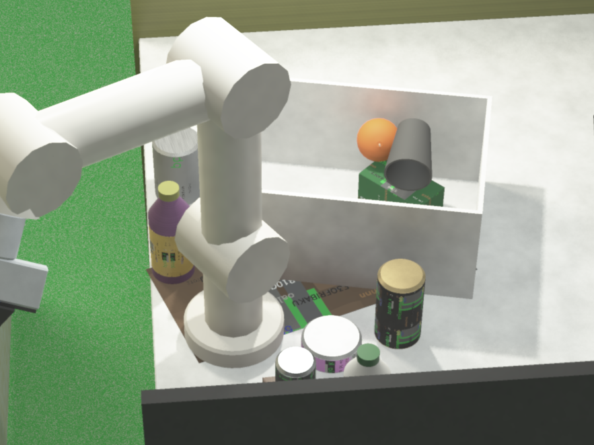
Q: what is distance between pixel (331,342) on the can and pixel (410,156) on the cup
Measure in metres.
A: about 0.3 m
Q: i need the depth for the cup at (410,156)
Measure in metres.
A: about 2.46 m
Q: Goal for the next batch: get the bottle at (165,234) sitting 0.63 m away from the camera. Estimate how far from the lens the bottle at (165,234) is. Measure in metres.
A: about 2.42 m
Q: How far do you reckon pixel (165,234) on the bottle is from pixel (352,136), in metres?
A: about 0.37 m
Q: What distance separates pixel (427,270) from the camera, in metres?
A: about 2.44 m
